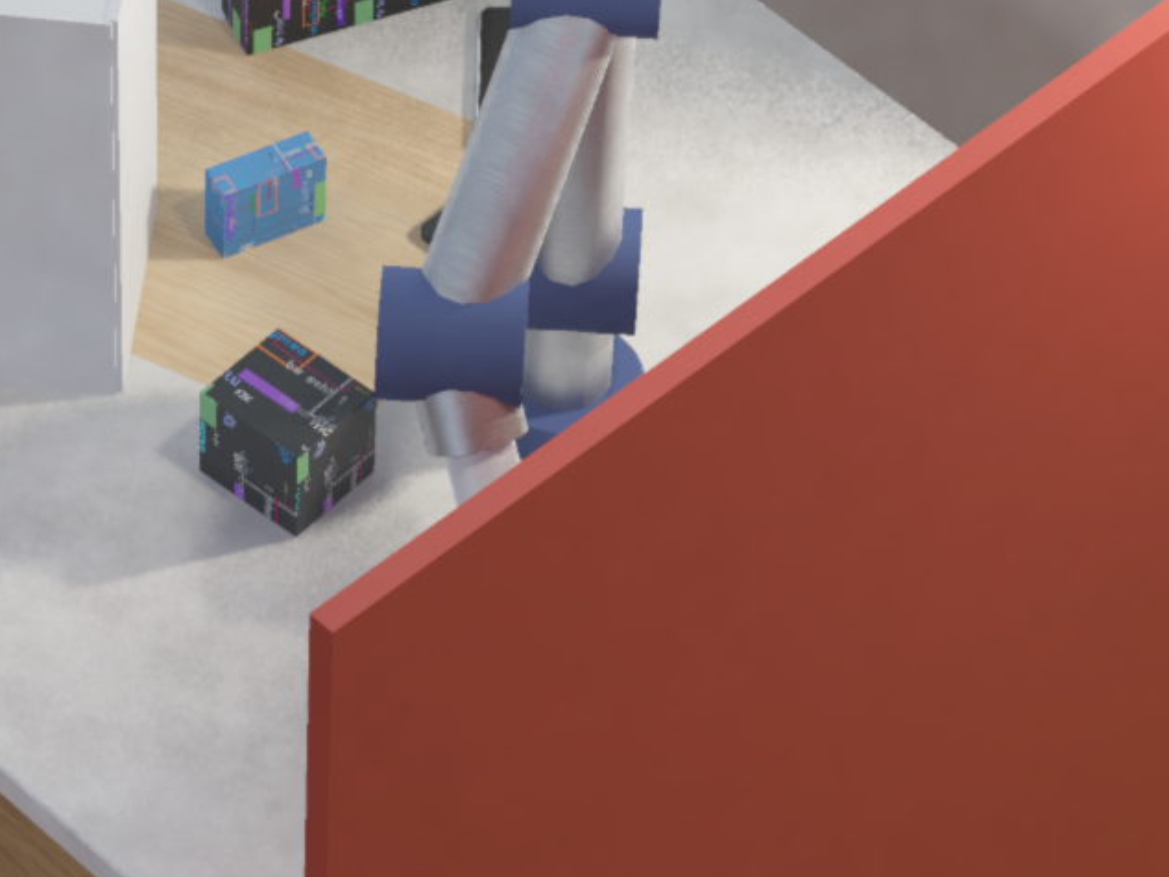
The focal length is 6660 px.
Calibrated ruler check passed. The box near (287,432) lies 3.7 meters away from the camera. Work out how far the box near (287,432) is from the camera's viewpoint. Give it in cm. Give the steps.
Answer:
Depth = 370.0 cm, as given
There's nothing to calculate: the depth is 370.0 cm.
